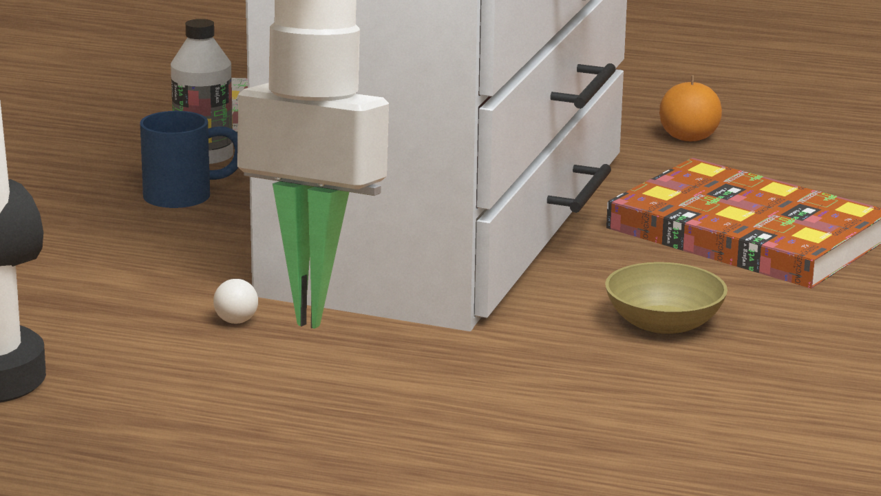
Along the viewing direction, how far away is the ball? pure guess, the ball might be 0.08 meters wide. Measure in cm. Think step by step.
Real size ≈ 3.8 cm
Opposite edges: (220, 285), (251, 316)
Apparent size = √((251 − 220)² + (316 − 285)²) = 44 px
Focal length ≈ 2240 px
Distance = focal length × real size ÷ apparent size = 2240 × 3.8 ÷ 44 = 193.5 cm
